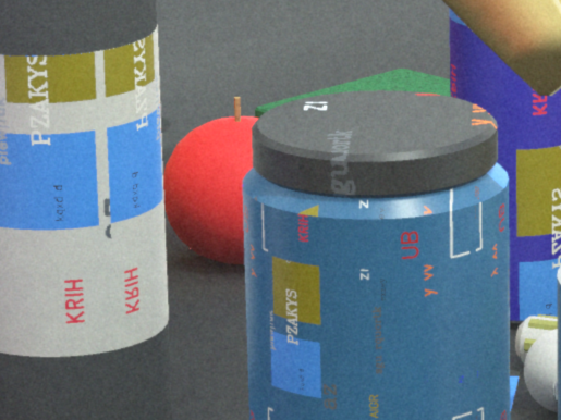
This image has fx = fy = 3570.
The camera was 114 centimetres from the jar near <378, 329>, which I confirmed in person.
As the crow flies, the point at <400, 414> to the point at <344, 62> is 67 centimetres.
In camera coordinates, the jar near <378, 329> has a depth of 114 centimetres.
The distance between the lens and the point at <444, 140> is 114 centimetres.
